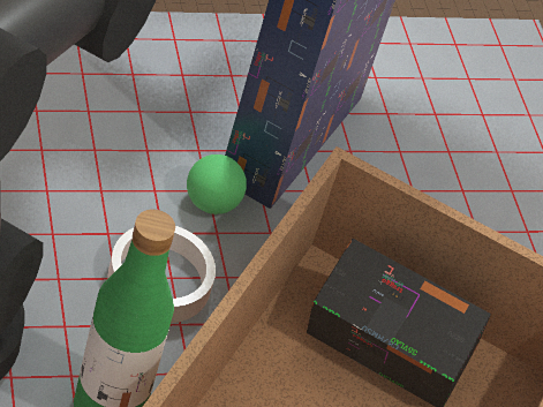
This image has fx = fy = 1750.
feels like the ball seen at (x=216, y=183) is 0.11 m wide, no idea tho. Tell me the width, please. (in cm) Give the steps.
Depth ≈ 158.3 cm
Endpoints: (187, 184), (246, 184)
Size in pixels = 246 - 187 = 59 px
Physical size = depth · size in pixels / focal length = 158.3 · 59 / 1750 = 5.3 cm
